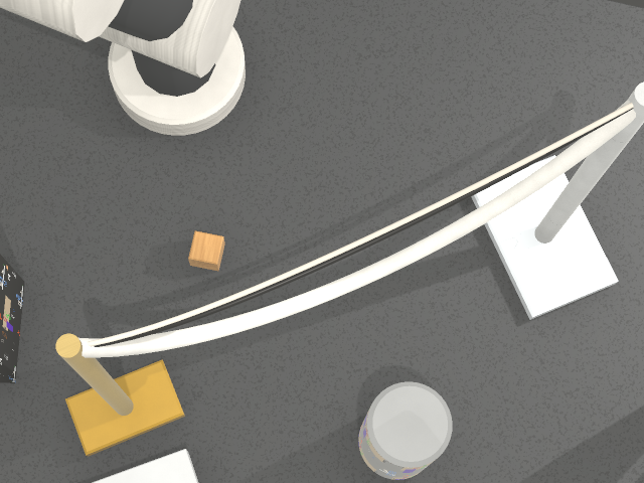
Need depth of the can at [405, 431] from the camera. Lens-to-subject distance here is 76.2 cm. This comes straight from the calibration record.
The depth is 76.2 cm.

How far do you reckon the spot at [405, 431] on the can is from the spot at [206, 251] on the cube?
20.9 cm

